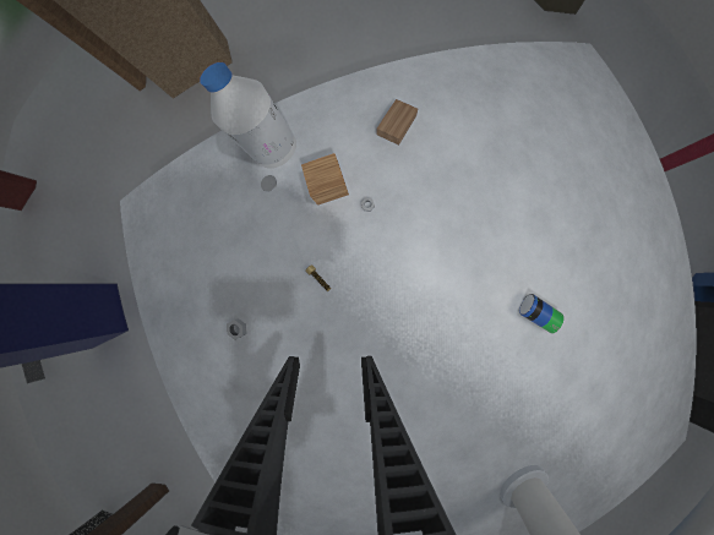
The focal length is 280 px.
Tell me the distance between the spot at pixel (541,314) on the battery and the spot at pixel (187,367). 53.4 centimeters
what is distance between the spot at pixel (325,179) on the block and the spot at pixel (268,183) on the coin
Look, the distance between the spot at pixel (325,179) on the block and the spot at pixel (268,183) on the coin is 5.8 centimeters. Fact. 5.8 centimeters
